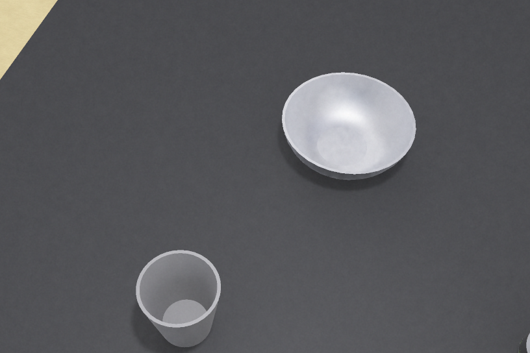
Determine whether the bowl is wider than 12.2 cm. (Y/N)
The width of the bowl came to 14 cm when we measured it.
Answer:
Y
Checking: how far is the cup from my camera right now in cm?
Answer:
55.1 cm
